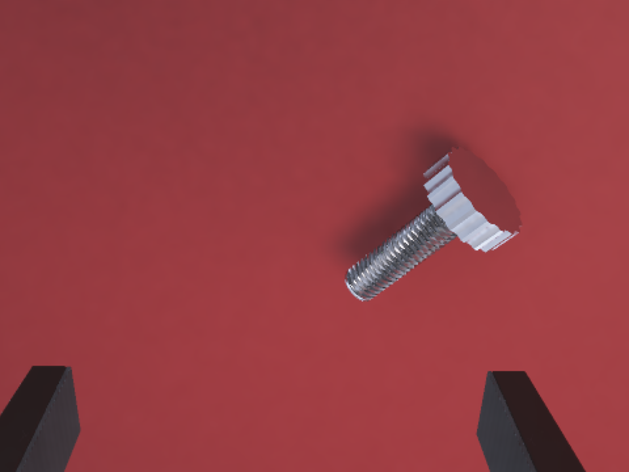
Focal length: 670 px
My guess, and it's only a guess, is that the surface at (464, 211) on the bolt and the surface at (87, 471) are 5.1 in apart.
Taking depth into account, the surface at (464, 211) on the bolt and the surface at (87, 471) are 13.7 in apart.
